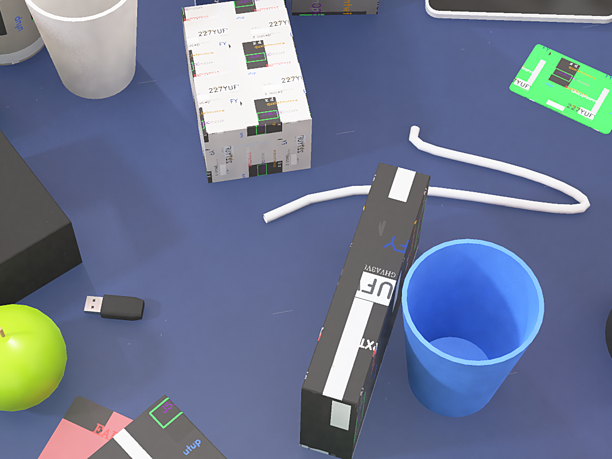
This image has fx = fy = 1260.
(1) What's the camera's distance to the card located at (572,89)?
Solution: The z-distance from the camera to the card located at (572,89) is 39.3 inches.
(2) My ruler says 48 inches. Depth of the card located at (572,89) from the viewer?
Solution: The camera sees the card located at (572,89) at a depth of 48 inches.
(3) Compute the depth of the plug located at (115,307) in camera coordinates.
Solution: The range from the camera to the plug located at (115,307) is 42.4 inches.
